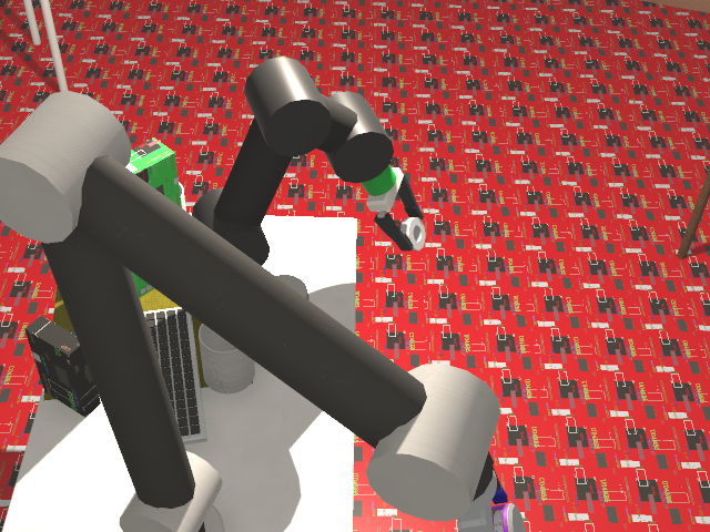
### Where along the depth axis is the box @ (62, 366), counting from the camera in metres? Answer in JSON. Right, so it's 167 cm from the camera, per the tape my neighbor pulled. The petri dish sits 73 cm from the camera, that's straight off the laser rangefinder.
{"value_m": 1.67}

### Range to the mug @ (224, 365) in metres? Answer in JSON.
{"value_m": 1.74}

